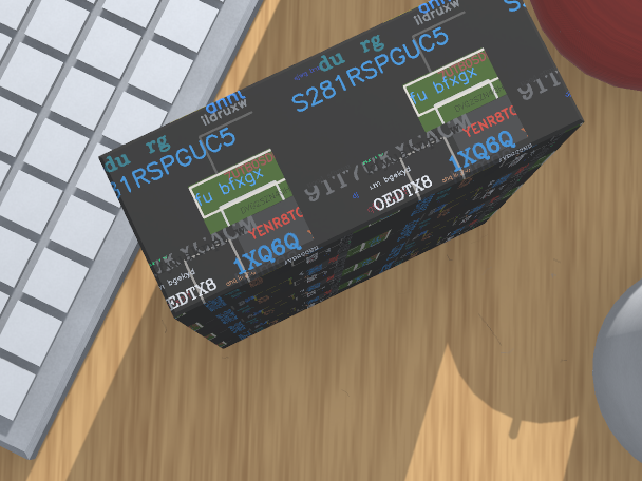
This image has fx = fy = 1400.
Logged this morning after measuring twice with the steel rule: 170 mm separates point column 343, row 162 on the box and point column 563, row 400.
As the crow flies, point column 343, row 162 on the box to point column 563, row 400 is 170 mm.
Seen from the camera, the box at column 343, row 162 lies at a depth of 259 mm.
